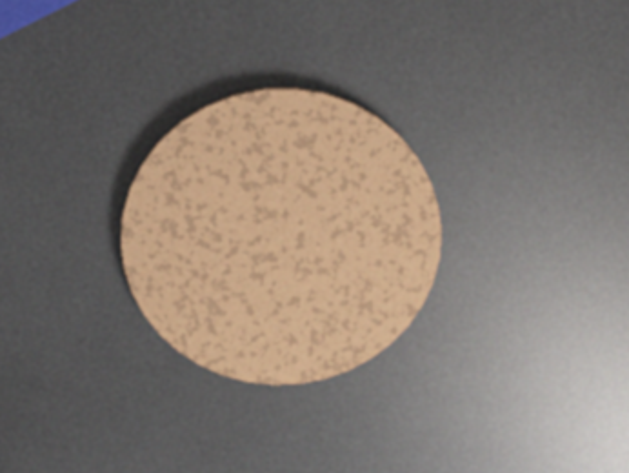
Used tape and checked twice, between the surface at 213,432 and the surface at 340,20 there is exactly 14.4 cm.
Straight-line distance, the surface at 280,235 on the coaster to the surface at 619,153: 10.6 cm.
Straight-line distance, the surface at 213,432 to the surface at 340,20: 14.4 cm.
